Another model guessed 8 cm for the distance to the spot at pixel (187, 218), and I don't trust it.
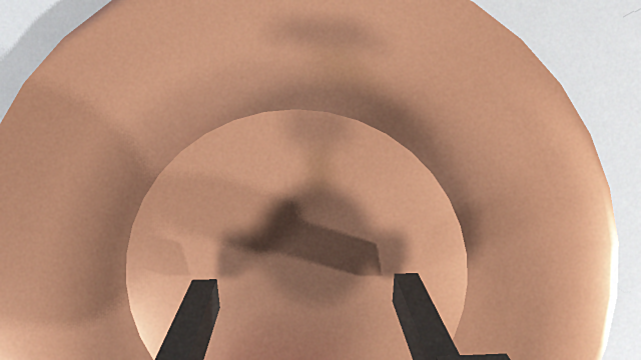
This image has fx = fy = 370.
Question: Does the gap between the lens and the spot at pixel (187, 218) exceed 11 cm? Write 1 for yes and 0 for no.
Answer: 1

